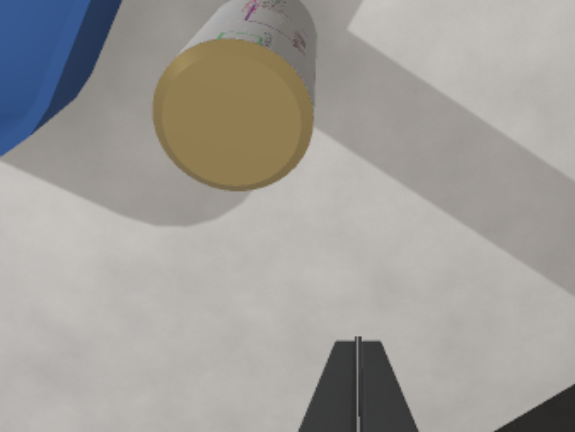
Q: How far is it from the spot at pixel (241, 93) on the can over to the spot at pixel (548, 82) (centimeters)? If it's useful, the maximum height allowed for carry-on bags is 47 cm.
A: 20.4 cm
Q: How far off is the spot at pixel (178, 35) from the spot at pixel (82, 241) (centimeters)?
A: 14.1 cm
